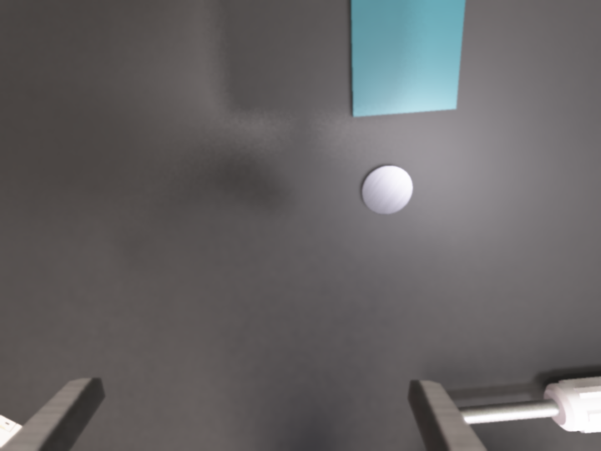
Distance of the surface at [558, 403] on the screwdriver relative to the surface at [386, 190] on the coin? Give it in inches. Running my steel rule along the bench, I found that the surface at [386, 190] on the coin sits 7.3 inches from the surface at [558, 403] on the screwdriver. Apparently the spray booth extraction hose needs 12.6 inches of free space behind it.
7.3 inches.
